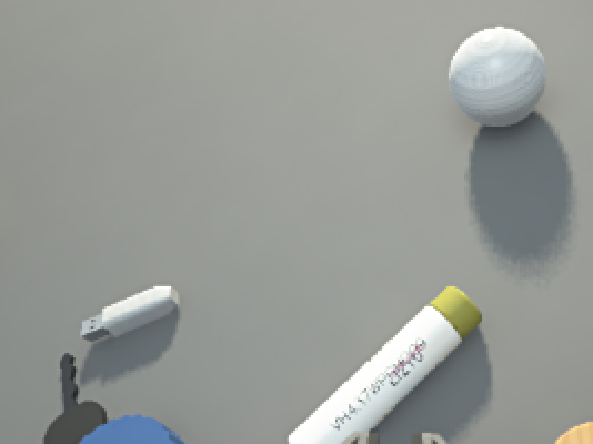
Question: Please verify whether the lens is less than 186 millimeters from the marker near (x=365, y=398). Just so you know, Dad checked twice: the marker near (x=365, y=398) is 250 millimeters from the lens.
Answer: Nope.

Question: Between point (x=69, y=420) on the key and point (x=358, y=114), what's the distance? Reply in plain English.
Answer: The 3D distance between point (x=69, y=420) on the key and point (x=358, y=114) comes to 201 millimeters.

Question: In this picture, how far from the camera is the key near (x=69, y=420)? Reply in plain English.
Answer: Along the camera's viewing axis, the key near (x=69, y=420) is 325 millimeters out.

